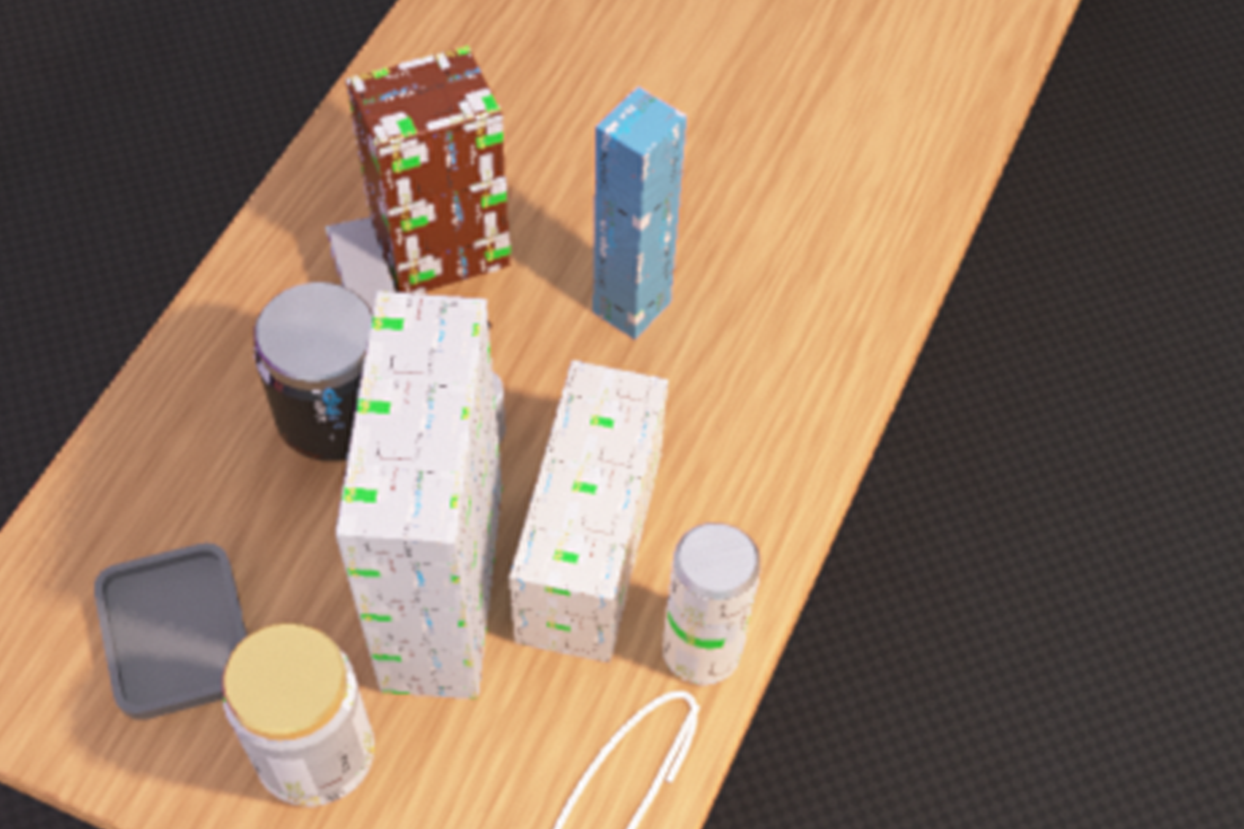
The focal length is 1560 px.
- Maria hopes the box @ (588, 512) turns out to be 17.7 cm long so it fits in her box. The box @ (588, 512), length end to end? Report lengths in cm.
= 18.7
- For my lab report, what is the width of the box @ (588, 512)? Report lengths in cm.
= 7
